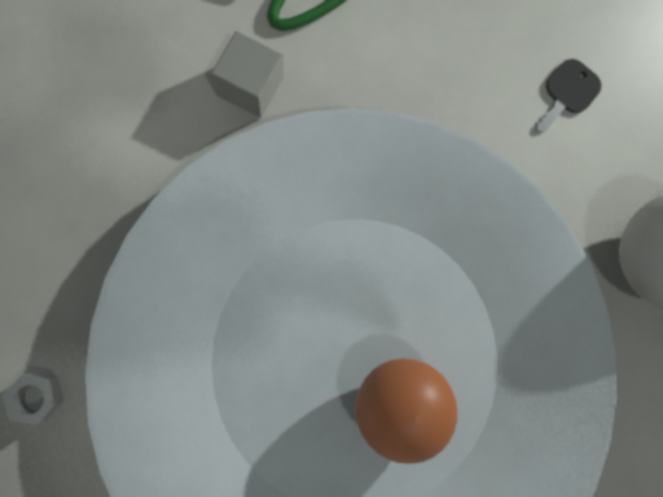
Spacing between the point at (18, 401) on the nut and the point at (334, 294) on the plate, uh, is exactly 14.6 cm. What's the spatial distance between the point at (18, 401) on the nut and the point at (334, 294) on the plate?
14.6 cm
